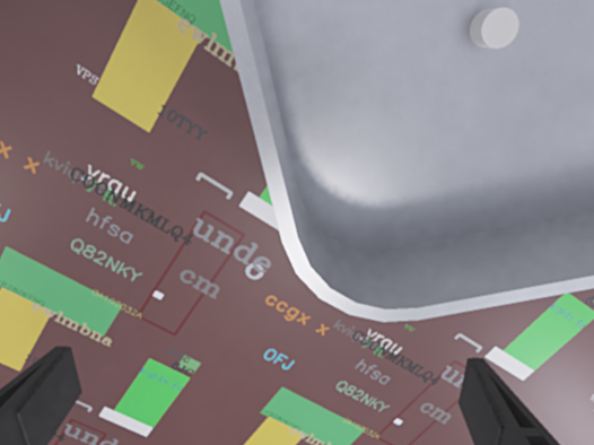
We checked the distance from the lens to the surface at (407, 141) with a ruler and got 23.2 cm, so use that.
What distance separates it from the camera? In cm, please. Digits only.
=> 23.2
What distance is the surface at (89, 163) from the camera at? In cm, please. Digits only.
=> 24
